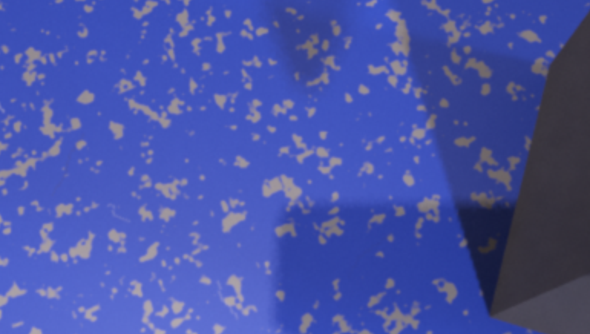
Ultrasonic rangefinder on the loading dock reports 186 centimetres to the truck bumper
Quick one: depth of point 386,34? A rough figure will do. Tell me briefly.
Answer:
Point 386,34 sits 19 centimetres from the camera.
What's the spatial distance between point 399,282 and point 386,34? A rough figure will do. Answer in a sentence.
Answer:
The direct distance between point 399,282 and point 386,34 works out to 6 centimetres.
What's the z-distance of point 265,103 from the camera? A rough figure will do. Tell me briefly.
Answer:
The depth at point 265,103 is 18 centimetres.
